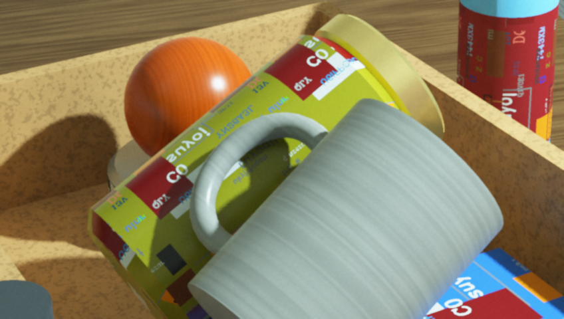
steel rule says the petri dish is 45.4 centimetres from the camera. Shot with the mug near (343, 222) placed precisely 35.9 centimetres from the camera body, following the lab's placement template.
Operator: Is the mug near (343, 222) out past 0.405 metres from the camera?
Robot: No
